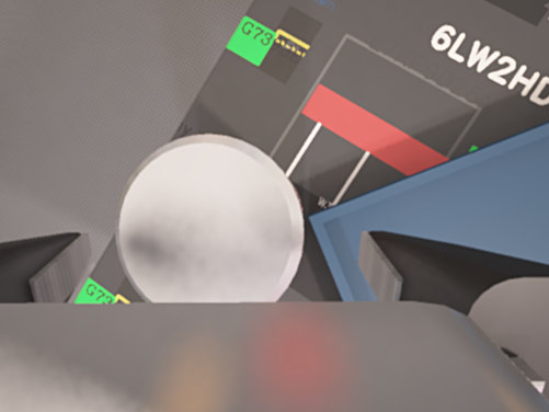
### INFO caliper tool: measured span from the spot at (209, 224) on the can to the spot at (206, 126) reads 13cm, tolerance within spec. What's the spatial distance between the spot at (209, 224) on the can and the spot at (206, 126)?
13cm

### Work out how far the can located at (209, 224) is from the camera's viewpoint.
12cm

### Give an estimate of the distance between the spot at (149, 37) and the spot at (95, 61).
23cm

